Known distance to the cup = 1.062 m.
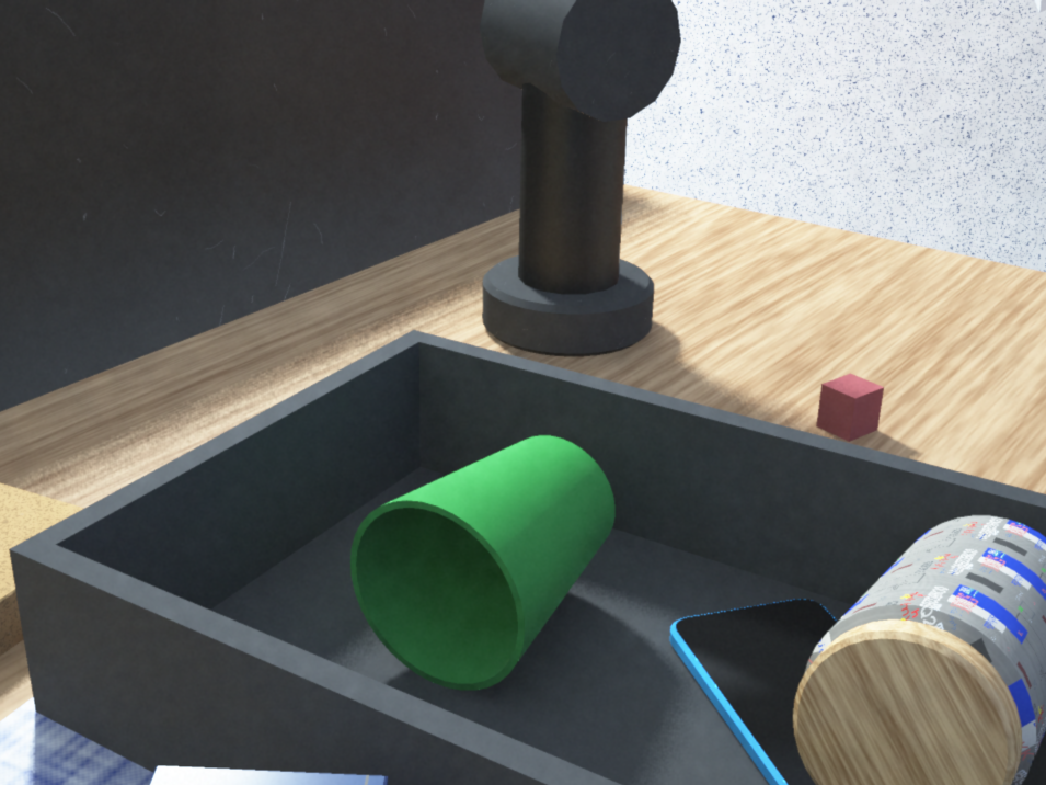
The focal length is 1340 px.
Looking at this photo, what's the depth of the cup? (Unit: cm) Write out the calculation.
Depth ≈ 106.2 cm (given)
There's nothing to calculate: the depth is 106.2 cm.
